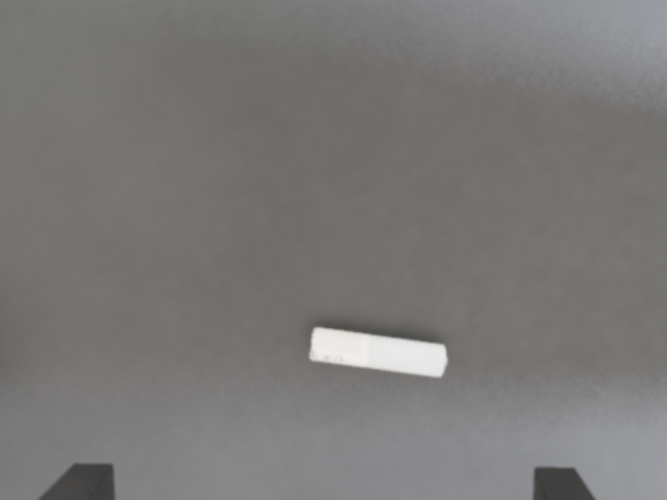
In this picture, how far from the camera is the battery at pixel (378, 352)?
Approximately 291 mm

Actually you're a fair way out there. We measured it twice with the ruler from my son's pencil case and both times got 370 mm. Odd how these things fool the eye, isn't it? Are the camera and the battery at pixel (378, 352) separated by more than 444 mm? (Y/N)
N

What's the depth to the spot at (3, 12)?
Approximately 354 mm

